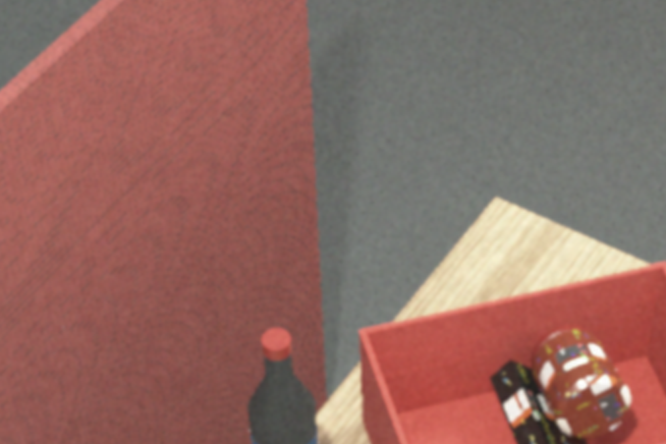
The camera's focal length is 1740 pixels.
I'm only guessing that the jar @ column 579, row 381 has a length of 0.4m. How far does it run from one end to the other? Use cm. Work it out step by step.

Depth ≈ 204.3 cm
Endpoints: (552, 329), (606, 432)
Size in pixels = sqrt((606 - 552)^2 + (432 - 329)^2) = 116 px
True size = depth * size in pixels / focal length = 204.3 * 116 / 1740 = 13.6 cm
